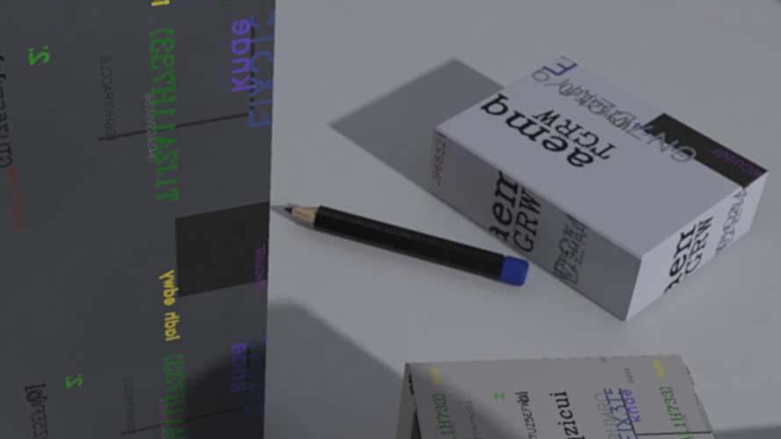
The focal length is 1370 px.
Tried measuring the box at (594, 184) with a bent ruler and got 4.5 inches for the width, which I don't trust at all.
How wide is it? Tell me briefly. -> Something like 3.7 inches.
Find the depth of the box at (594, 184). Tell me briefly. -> Looks like 17.9 inches.
